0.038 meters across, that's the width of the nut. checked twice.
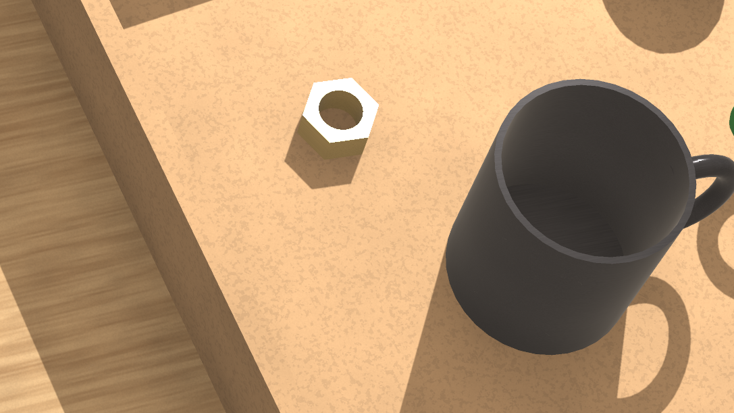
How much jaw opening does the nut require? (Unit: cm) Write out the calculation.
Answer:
Actual span = 3.8 cm (your figure)
Answer: 3.8 cm
